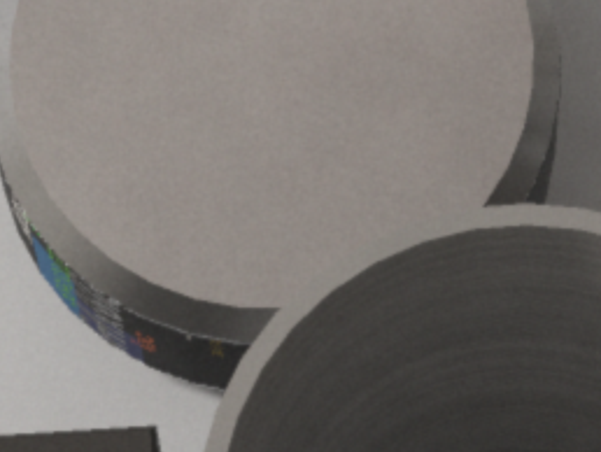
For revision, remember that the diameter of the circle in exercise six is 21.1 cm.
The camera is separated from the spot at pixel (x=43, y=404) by 75.5 cm.
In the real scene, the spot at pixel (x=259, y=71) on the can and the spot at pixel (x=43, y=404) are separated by 6.3 cm, point to point.
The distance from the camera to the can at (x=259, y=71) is 73.3 cm.
